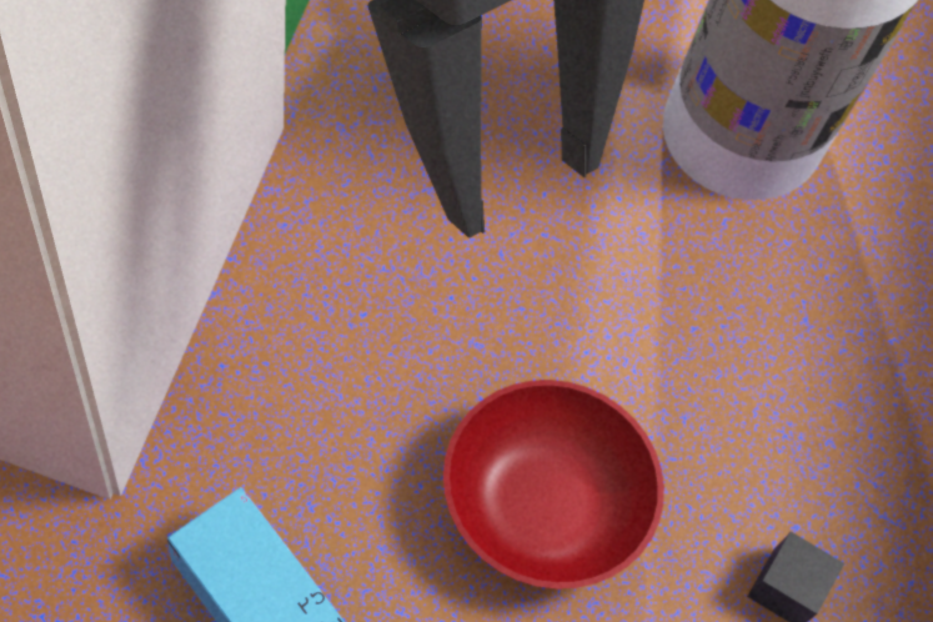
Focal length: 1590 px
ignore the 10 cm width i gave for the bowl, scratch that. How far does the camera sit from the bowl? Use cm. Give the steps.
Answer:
Physical size ≈ 10.4 cm
Endpoints: (444, 483), (663, 483)
Apparent size = 663 - 444 = 219 px
Depth = focal length · physical size / apparent size = 1590 · 10.4 / 219 = 75.5 cm
